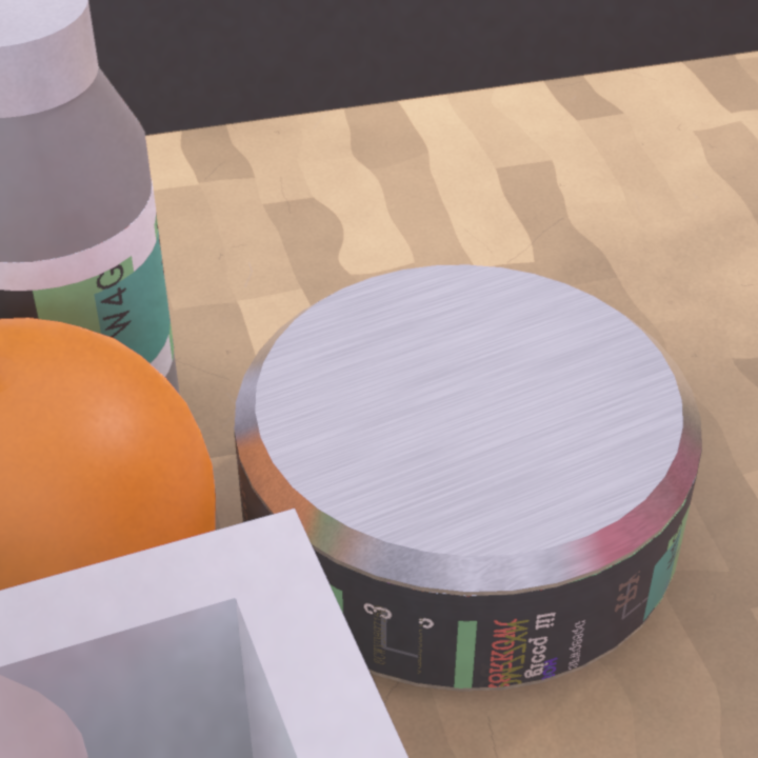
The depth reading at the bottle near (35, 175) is 9.1 inches.
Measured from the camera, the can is 9.1 inches away.
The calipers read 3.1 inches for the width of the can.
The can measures 3.1 inches across.
